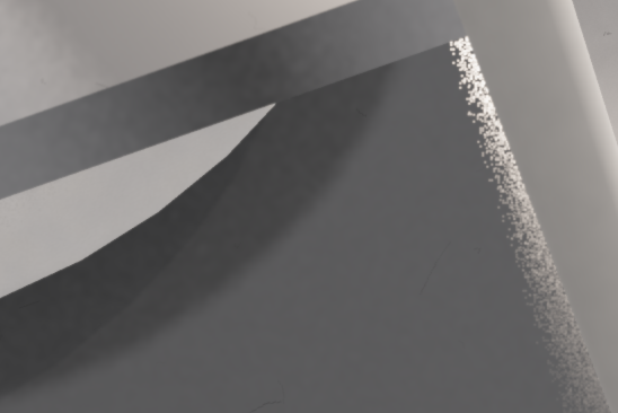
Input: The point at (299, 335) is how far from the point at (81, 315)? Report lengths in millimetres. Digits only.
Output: 52
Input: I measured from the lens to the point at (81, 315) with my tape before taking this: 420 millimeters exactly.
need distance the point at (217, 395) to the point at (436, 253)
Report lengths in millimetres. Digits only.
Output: 54
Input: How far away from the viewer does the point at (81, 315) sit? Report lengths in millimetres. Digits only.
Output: 420
